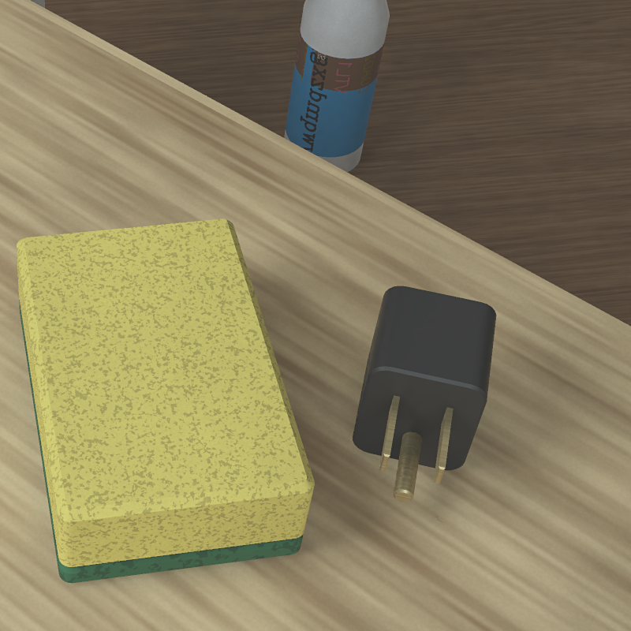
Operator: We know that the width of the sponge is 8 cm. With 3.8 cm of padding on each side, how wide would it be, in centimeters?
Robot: 15.6 cm
